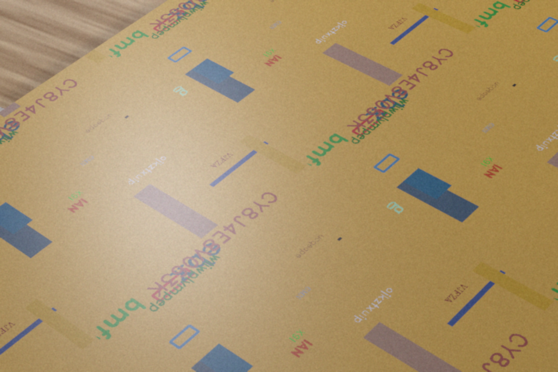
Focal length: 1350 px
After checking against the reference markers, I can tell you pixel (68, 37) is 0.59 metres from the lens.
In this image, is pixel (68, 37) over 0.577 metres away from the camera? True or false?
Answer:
True.
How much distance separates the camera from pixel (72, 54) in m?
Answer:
0.581 metres.
